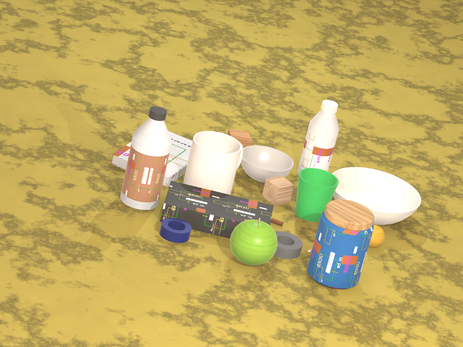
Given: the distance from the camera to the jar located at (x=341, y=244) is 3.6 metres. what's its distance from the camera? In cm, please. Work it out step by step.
Depth ≈ 360.0 cm (as stated)
Answer: 360.0 cm
